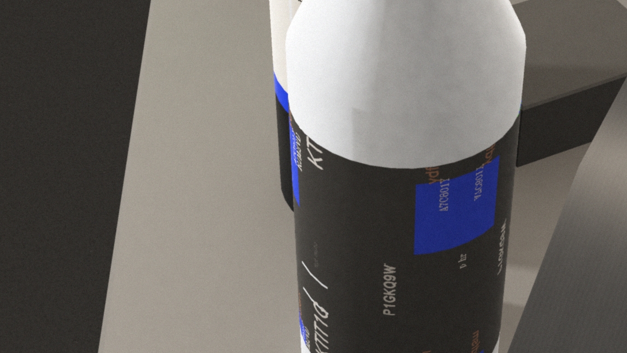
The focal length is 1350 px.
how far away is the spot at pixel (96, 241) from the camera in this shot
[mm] 1684 mm.
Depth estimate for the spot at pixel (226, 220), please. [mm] 424 mm.
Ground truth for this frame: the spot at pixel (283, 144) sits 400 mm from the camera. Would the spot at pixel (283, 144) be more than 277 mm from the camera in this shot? Yes.
